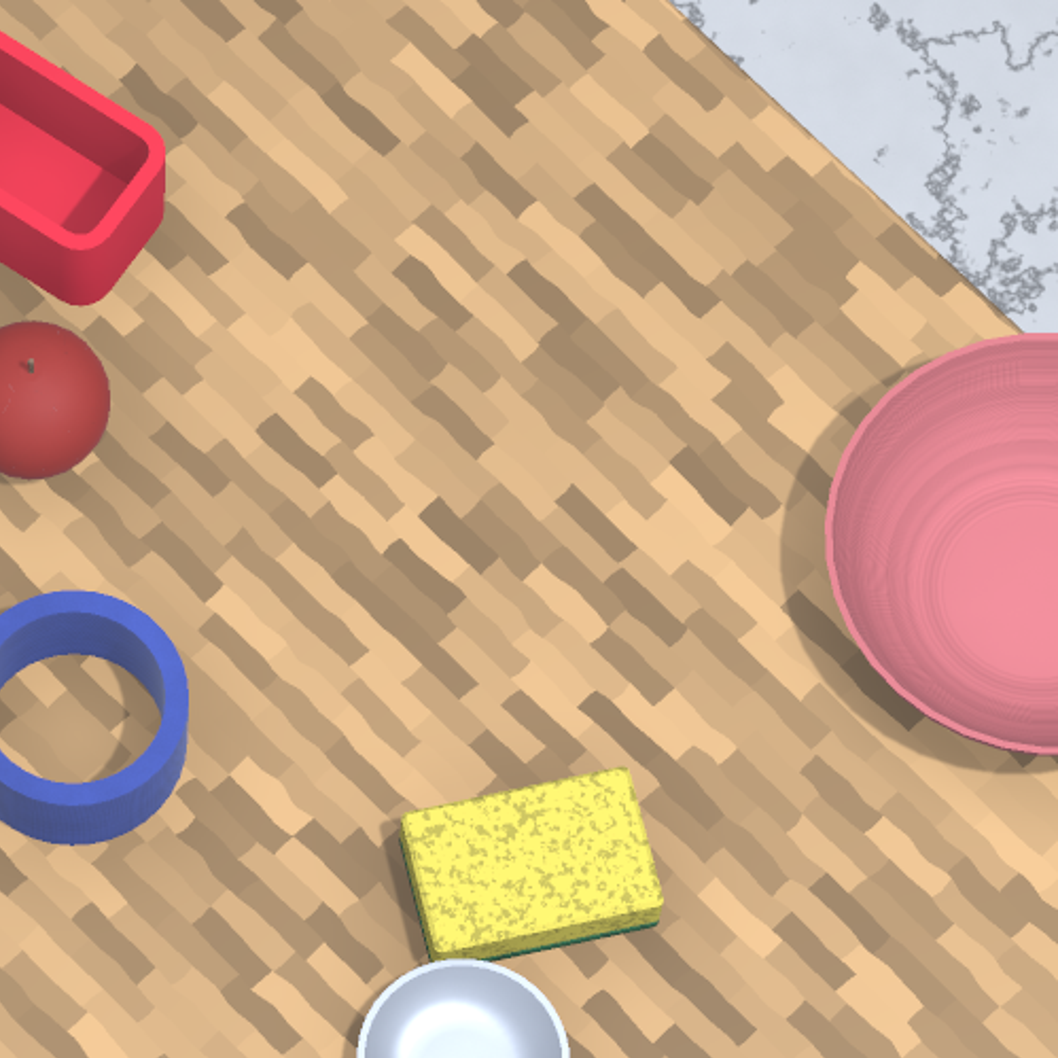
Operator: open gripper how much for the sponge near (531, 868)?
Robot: 0.07 metres
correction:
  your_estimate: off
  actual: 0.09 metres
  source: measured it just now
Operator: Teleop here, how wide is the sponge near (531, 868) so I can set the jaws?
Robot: 0.09 metres
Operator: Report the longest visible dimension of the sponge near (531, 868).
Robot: 0.13 metres
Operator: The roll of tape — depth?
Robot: 4.12 metres
